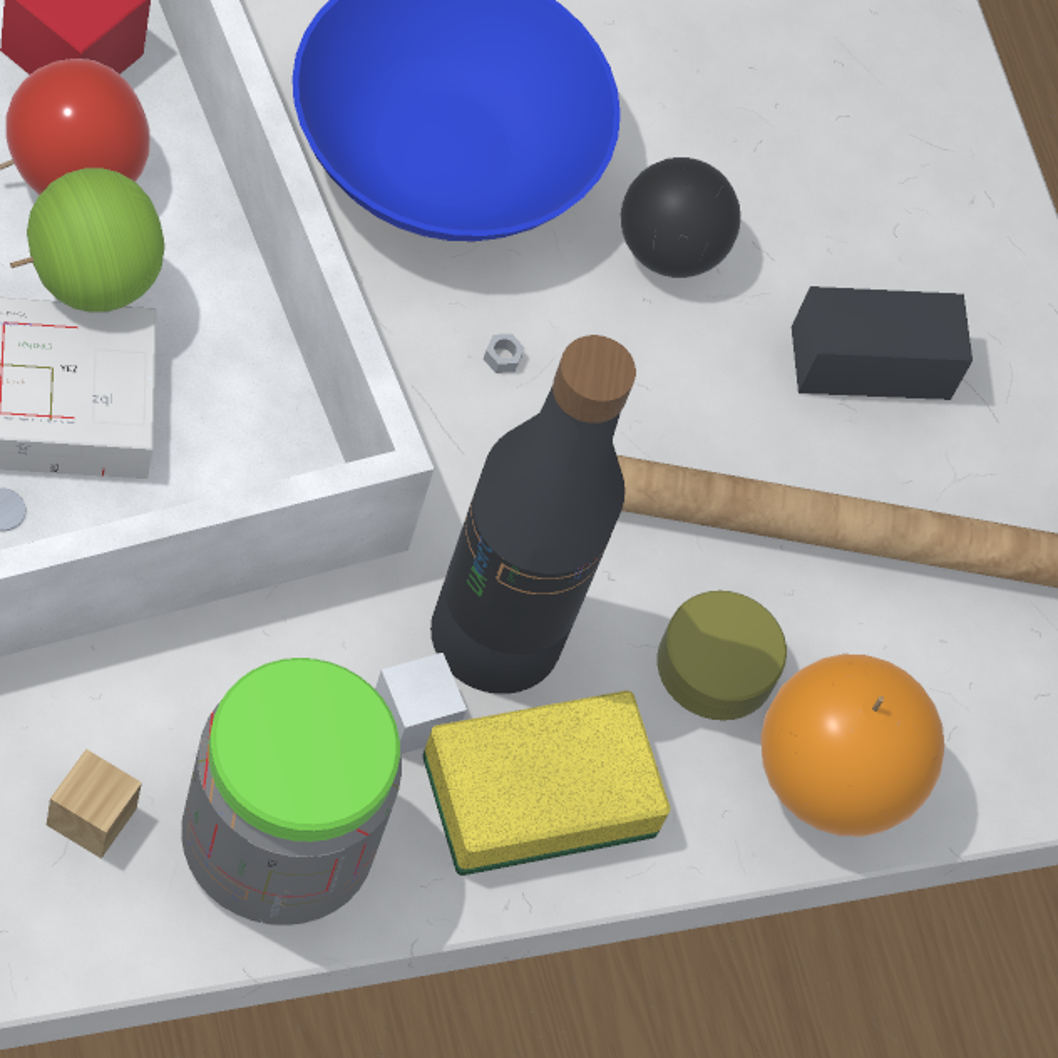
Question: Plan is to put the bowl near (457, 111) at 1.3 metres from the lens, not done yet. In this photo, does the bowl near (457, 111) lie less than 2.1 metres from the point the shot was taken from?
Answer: Yes

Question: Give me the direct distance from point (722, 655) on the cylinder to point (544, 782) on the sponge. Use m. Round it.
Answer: 0.1 metres

